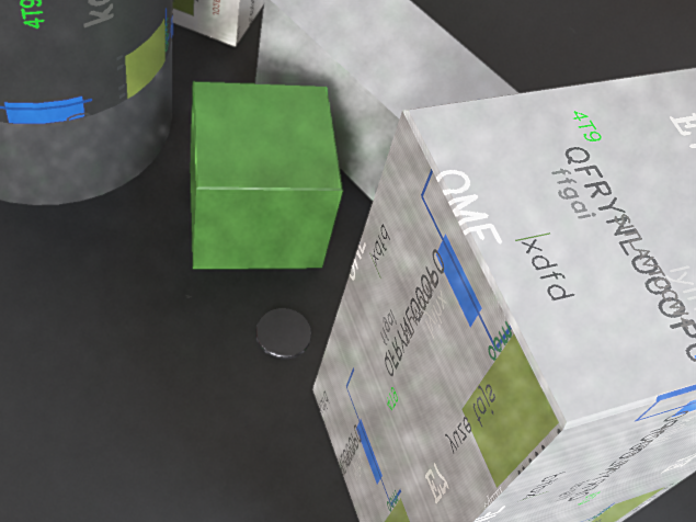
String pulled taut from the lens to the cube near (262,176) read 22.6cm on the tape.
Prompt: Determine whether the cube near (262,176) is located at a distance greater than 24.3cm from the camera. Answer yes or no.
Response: no

